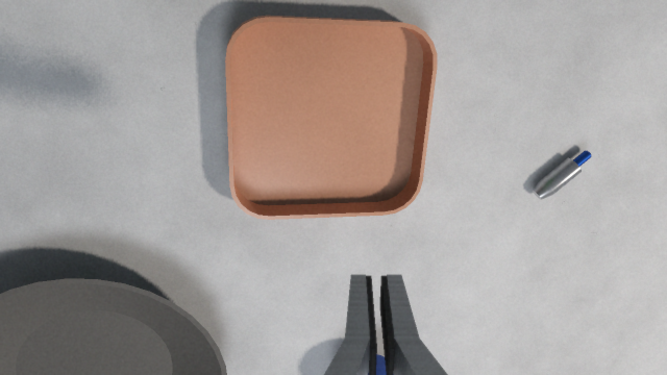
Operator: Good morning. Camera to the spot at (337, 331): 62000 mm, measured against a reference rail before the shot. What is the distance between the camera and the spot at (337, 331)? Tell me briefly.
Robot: I think there's been a mix-up: it looks like 308 mm, not 62000 mm.
